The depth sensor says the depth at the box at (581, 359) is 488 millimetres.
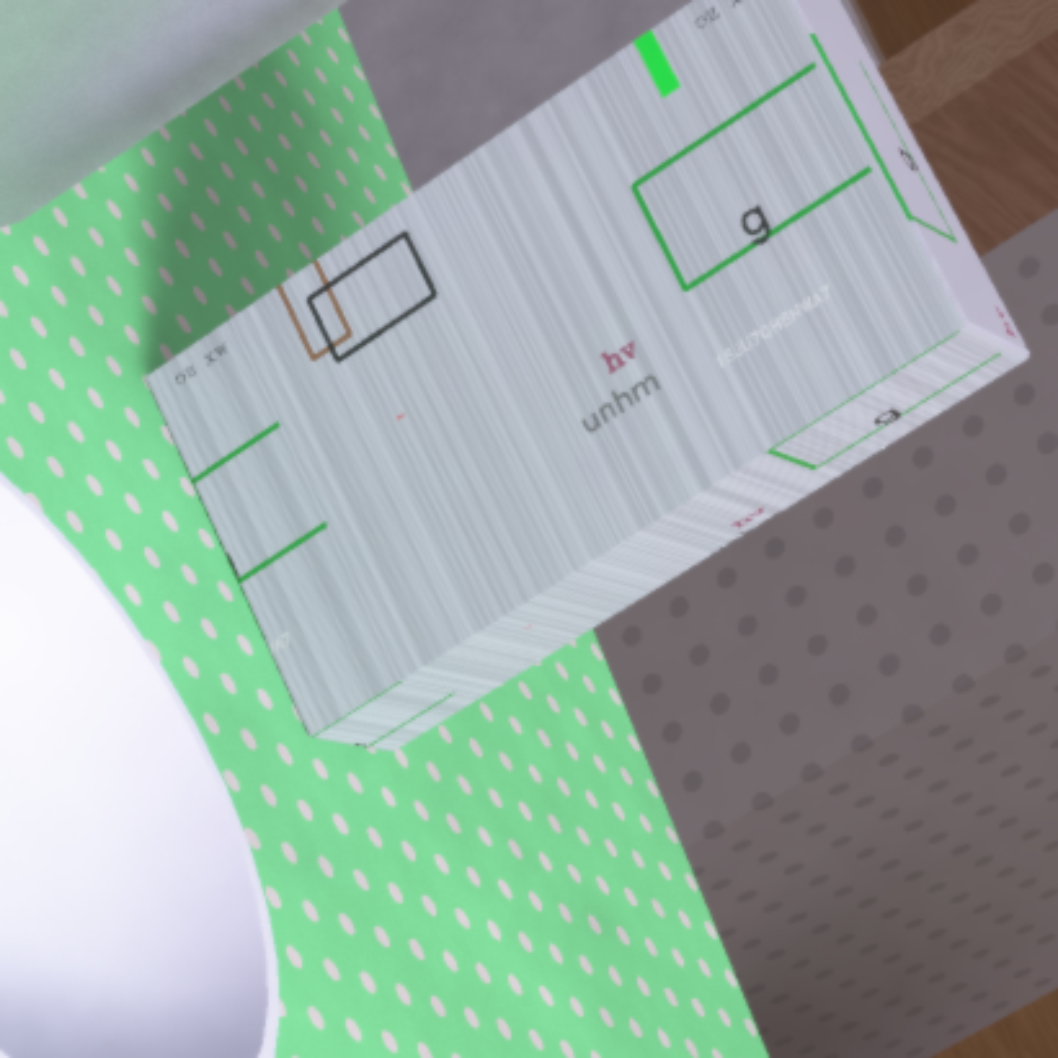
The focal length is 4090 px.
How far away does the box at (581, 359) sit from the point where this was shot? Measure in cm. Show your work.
Distance from the camera: about 48.8 cm (given)
So the depth is 48.8 cm.
